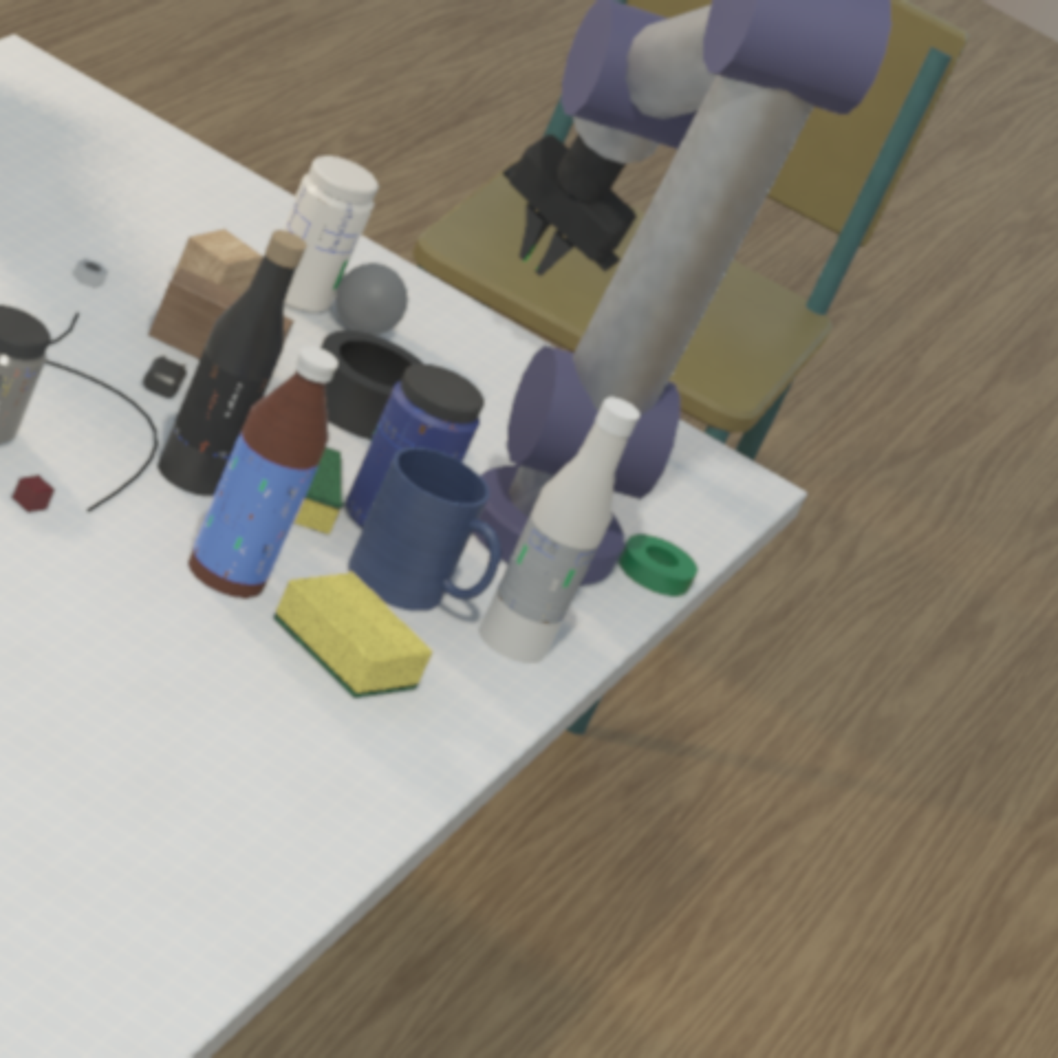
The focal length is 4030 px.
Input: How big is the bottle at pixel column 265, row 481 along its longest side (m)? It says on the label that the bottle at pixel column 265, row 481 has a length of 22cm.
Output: It's 0.22m long.
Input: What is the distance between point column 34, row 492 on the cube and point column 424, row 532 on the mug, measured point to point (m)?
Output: 0.32m
